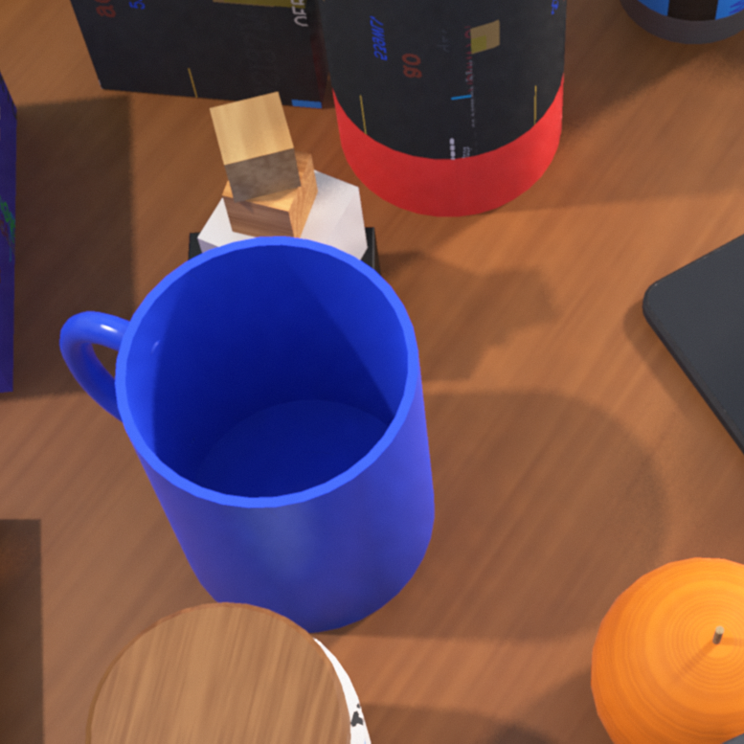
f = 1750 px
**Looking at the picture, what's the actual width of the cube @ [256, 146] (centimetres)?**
2.2

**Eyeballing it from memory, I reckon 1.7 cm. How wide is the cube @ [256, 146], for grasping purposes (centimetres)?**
2.2

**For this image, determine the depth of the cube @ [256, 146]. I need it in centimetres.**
54.1

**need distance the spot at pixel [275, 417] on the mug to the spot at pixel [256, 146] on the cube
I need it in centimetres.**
12.4

